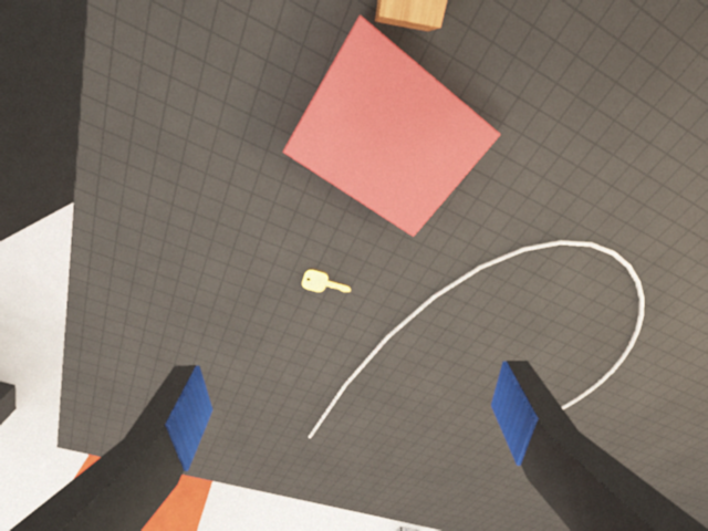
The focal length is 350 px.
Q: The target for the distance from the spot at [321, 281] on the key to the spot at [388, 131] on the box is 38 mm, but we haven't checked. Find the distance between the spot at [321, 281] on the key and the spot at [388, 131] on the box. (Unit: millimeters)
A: 142 mm
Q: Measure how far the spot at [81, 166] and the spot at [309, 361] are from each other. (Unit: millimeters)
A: 258 mm
